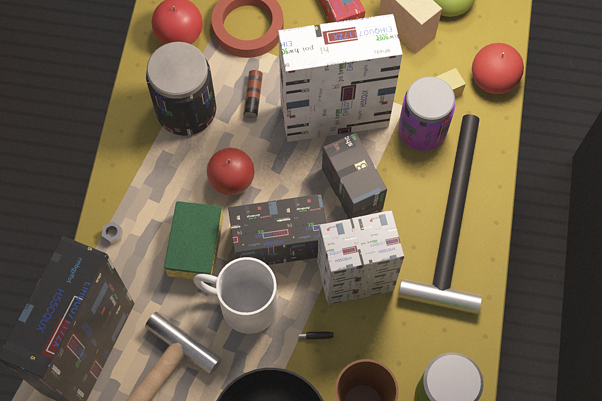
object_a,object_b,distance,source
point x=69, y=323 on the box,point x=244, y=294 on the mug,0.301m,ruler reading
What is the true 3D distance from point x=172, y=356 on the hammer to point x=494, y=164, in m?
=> 0.536
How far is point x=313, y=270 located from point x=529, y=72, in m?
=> 1.28
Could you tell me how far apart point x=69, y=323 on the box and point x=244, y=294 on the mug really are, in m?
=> 0.301
